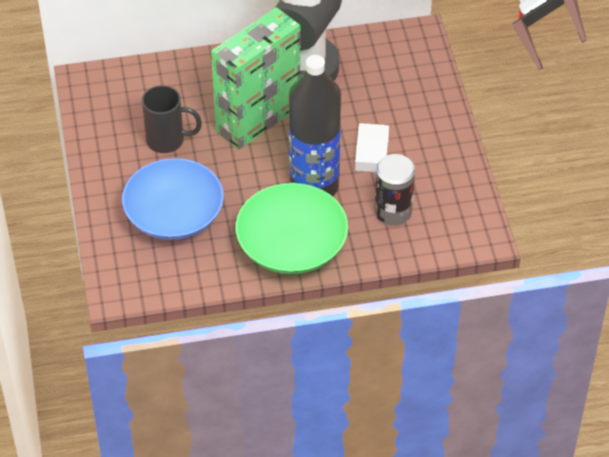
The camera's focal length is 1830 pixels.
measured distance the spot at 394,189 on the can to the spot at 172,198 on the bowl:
40 centimetres
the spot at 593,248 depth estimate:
416 centimetres
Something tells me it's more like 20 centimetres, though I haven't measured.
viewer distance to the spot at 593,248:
416 centimetres
